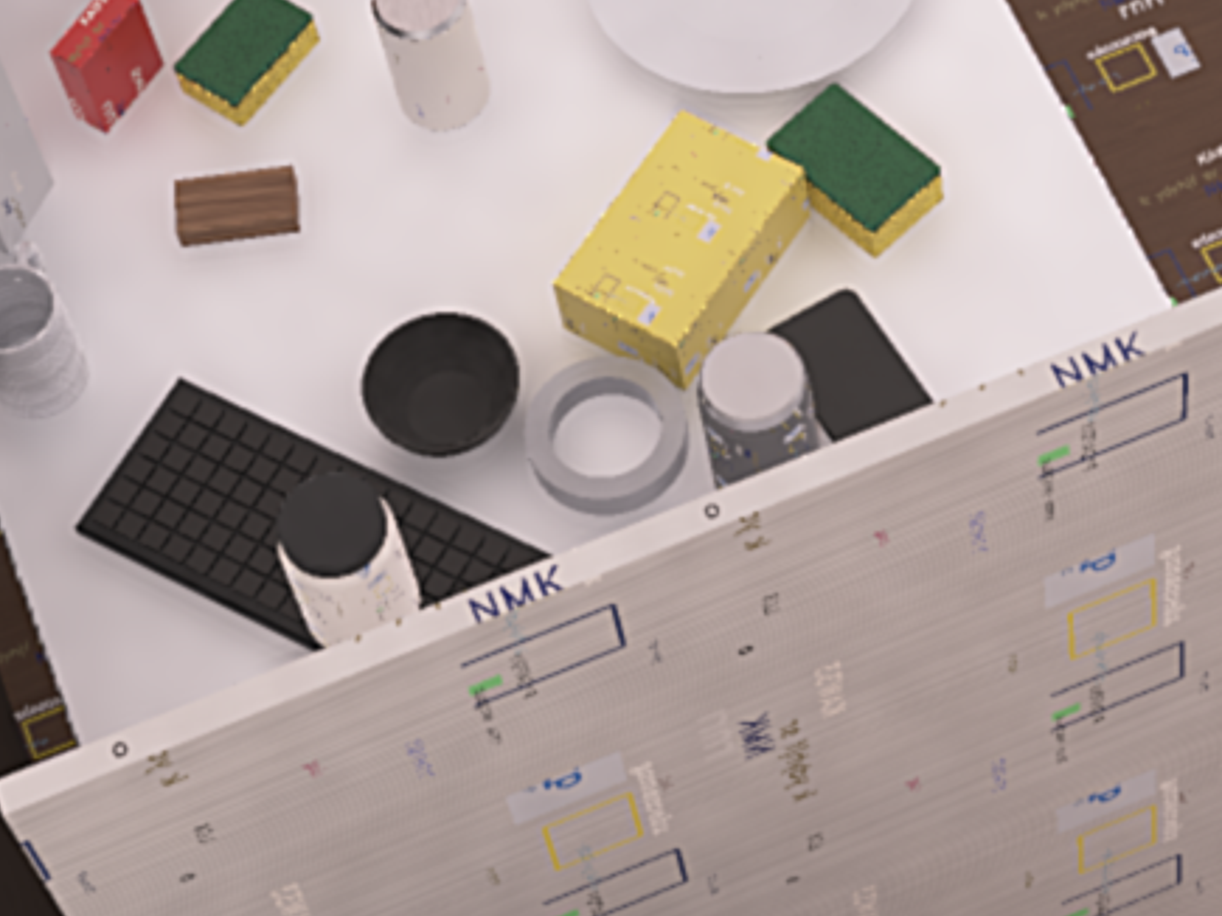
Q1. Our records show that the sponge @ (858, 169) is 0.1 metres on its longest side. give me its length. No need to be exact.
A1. 0.1 metres.

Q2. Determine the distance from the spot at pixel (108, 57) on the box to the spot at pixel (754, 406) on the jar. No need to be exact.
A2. 0.5 metres

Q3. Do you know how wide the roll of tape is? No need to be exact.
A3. 0.1 metres wide.

